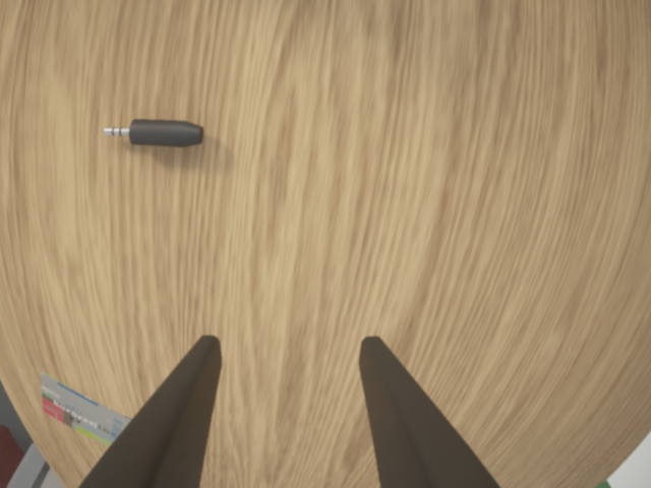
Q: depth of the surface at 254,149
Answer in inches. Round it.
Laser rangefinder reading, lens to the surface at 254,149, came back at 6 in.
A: 6
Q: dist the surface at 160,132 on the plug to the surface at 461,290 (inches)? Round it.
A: 7
